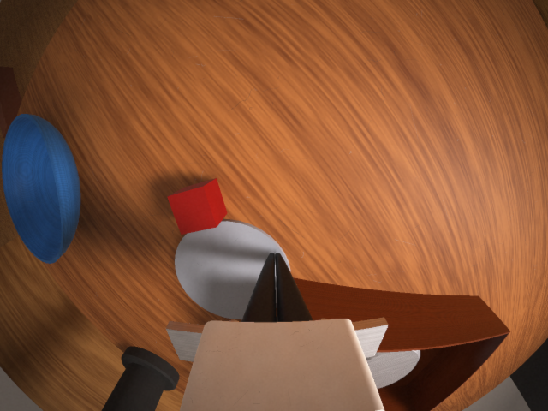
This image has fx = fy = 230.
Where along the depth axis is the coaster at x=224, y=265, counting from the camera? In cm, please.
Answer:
It's 17 centimetres away.
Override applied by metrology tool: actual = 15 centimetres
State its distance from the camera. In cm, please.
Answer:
Using the given value, 15 centimetres.
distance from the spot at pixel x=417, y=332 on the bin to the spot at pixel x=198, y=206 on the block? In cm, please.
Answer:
It comes to 15.7 centimetres.
